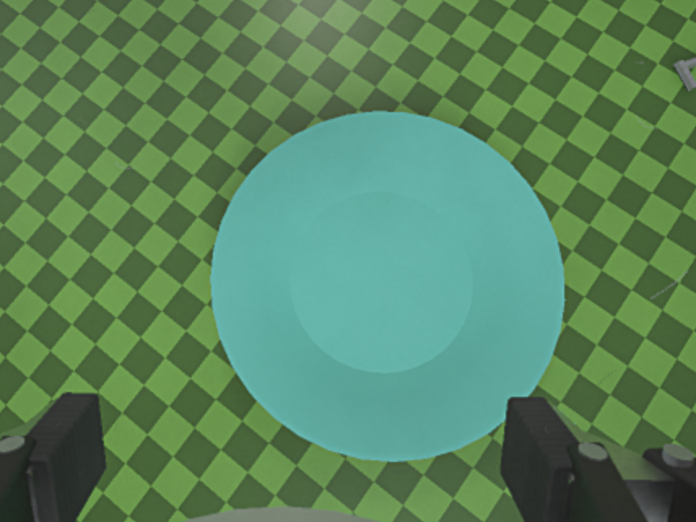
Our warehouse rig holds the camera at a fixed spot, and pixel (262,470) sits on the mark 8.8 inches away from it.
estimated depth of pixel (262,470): 8.8 inches
